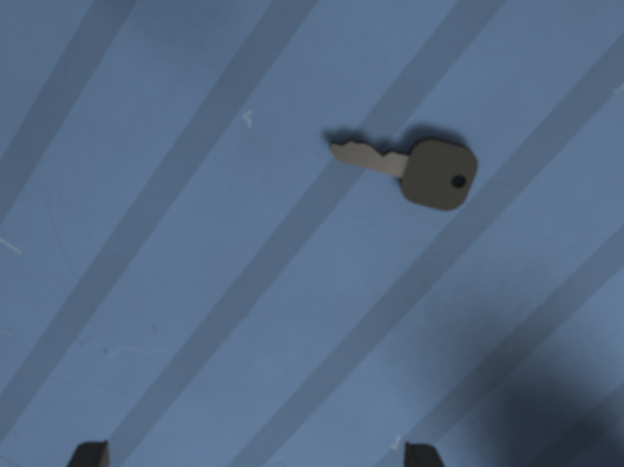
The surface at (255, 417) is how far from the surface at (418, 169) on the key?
98mm

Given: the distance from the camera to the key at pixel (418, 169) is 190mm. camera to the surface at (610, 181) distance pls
195mm

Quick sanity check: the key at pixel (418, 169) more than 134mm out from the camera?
yes

